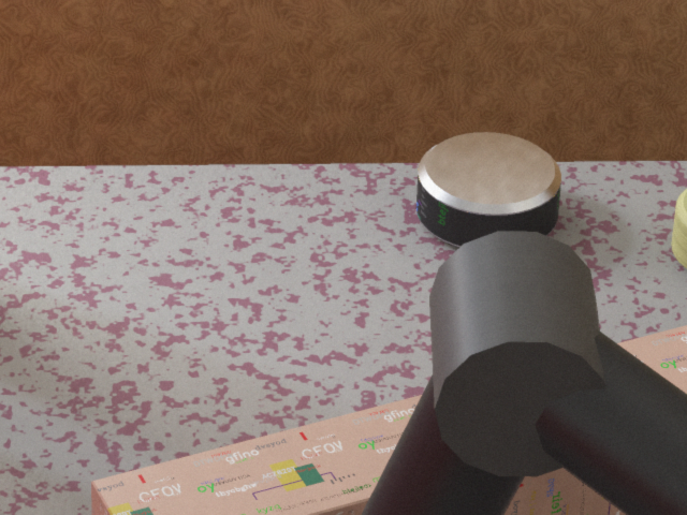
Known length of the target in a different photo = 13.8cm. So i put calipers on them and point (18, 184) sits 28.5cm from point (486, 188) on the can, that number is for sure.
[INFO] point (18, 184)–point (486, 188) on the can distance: 28.5cm
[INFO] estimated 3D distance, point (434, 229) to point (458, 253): 71.3cm
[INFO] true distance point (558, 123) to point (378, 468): 75cm
